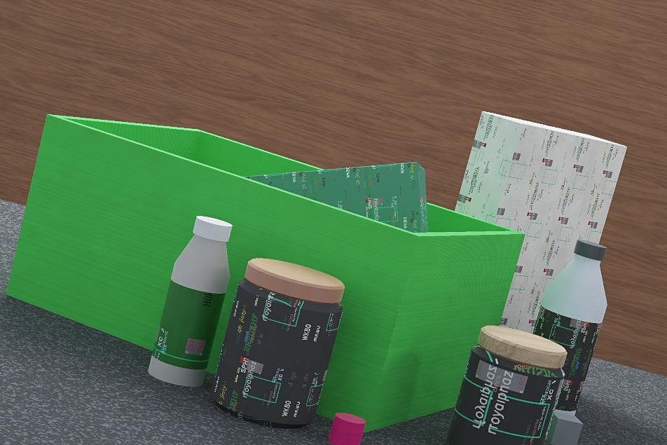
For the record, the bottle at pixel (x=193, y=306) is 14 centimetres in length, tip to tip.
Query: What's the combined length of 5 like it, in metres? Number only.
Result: 0.7
